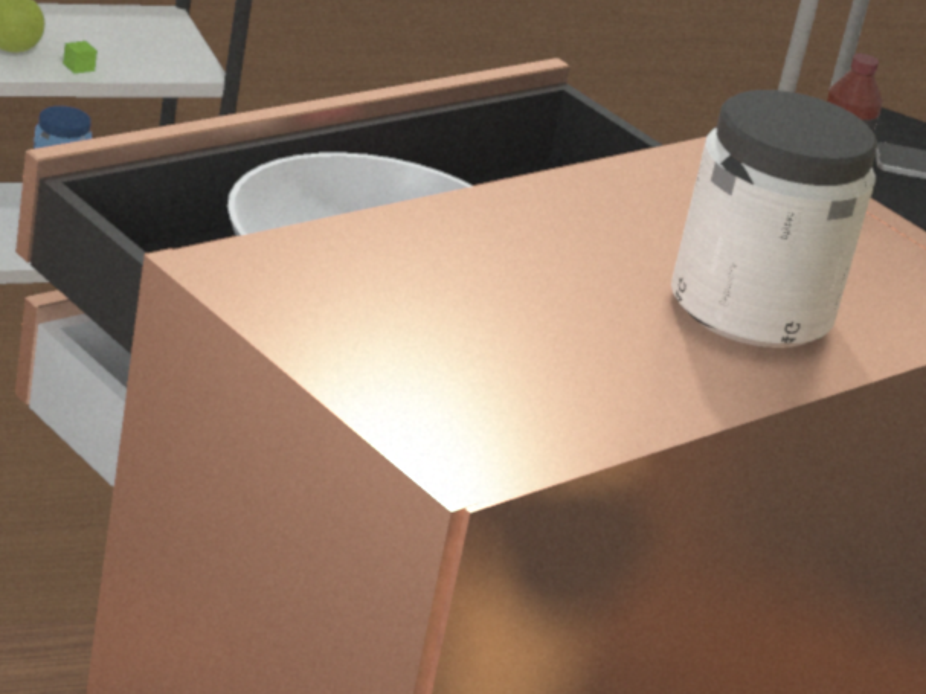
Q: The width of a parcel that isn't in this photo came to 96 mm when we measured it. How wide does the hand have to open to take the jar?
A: 82 mm
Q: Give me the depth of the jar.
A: 1192 mm
